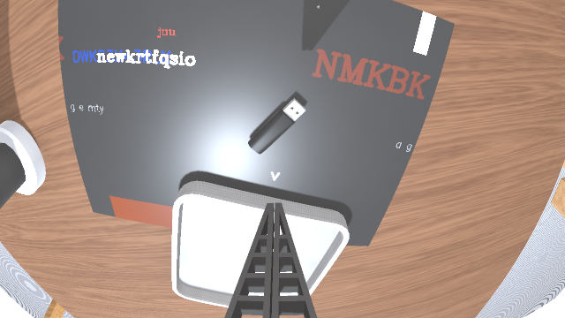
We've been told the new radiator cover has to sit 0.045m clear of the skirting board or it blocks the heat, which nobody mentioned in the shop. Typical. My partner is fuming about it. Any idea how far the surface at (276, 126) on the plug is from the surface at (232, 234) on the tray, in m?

0.13

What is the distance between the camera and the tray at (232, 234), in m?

0.267

